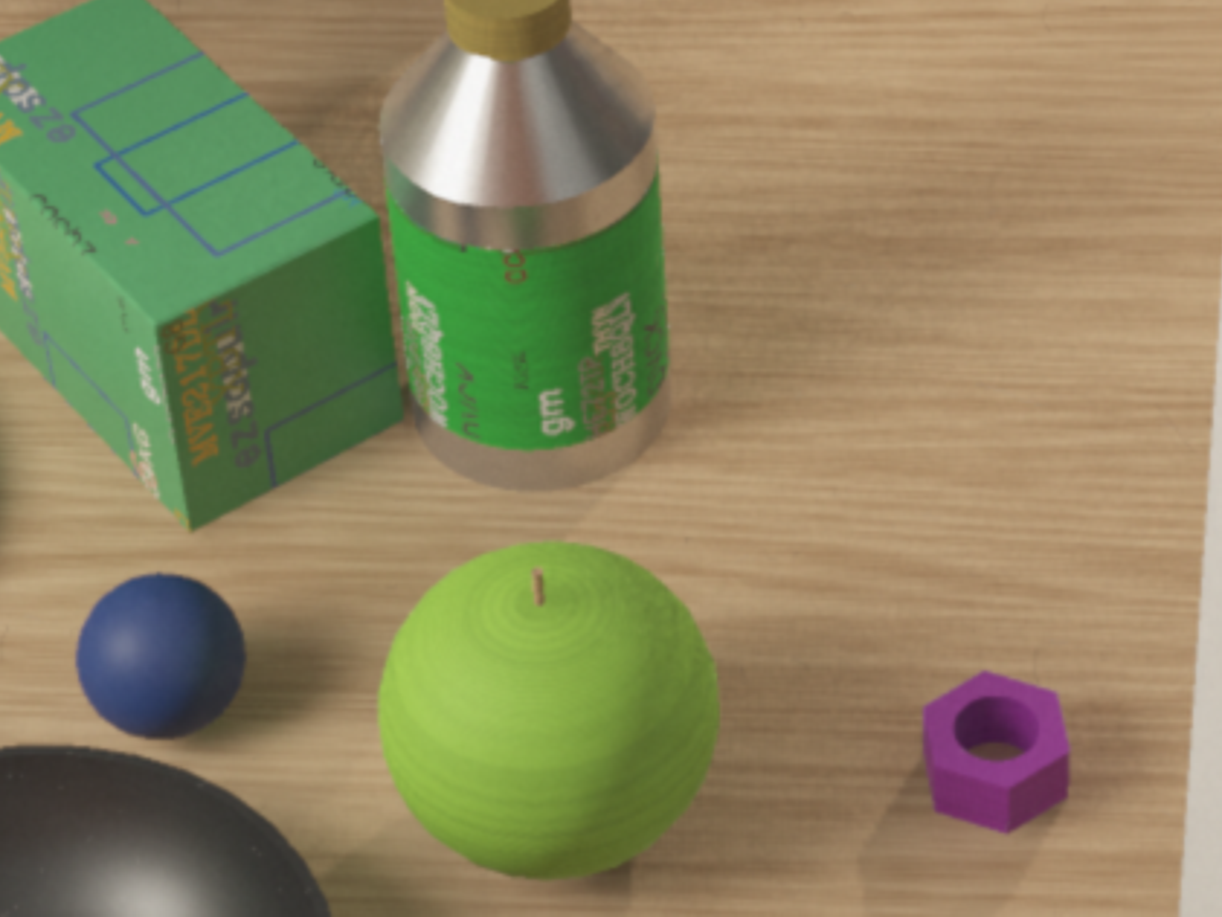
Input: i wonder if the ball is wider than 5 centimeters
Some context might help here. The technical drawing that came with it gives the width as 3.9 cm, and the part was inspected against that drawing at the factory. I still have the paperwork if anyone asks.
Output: No.
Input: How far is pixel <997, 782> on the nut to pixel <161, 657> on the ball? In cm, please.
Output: 19.8 centimeters.
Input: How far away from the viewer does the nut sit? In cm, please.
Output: 93.2 centimeters.
